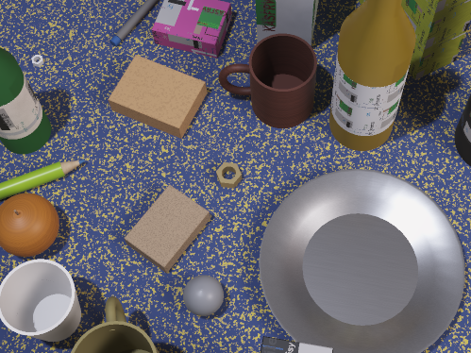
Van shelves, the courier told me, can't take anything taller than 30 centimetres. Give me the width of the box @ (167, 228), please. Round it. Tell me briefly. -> Approximately 8 centimetres.
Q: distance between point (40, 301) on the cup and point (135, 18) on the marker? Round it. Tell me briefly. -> ~37 centimetres
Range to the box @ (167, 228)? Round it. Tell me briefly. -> About 88 centimetres.
